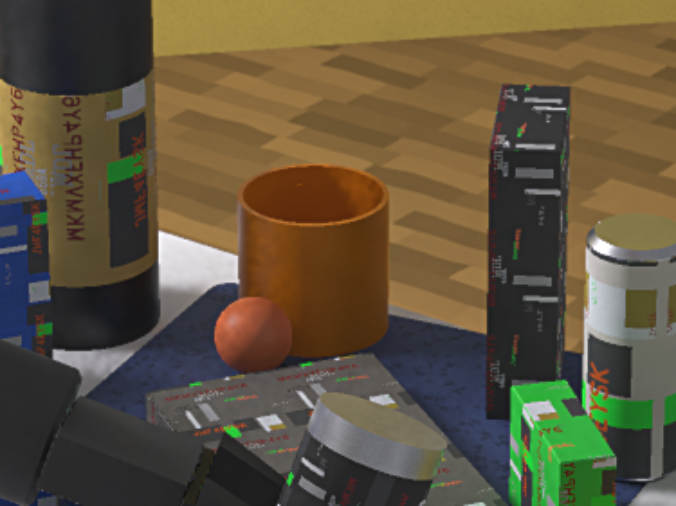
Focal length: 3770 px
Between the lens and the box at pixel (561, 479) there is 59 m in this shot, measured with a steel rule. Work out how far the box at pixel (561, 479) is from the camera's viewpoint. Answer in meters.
59 m can't be right. It looks like about 1.85 m.

